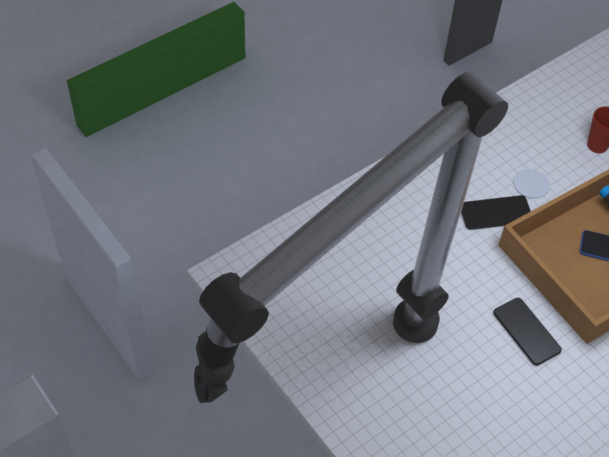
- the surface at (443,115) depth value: 5.4 feet.
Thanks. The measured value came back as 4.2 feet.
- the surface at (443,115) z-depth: 4.2 feet.
